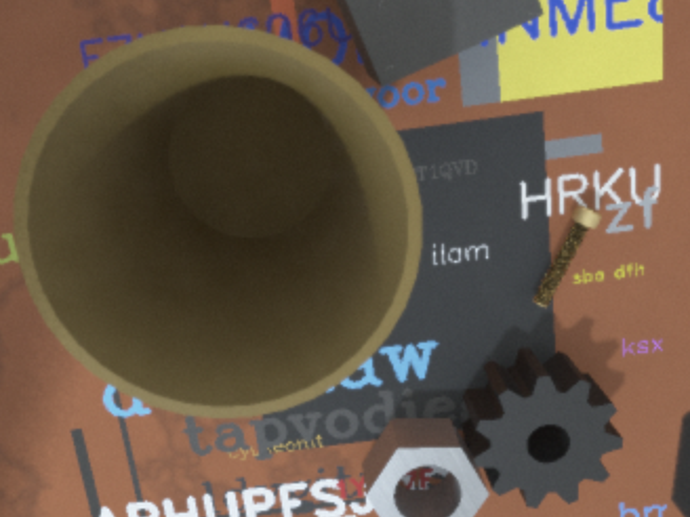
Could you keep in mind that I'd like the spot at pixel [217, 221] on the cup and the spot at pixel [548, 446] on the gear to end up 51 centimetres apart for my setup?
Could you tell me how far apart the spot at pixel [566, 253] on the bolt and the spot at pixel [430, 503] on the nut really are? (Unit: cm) 10.8 cm
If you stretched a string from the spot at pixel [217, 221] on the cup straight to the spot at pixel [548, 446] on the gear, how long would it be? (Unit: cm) 14.5 cm
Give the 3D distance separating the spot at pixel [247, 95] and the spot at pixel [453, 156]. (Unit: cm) 7.4 cm
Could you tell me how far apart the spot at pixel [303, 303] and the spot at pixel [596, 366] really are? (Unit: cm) 13.3 cm
